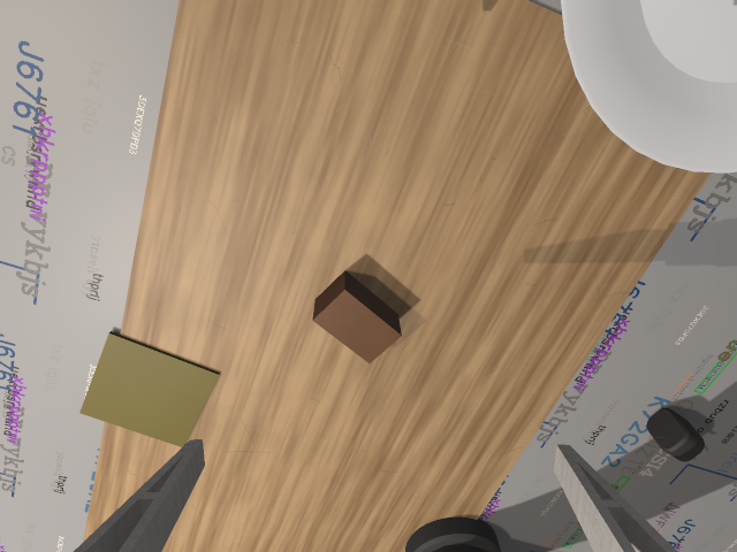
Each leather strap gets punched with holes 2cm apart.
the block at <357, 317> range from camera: 33cm
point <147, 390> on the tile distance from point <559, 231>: 32cm
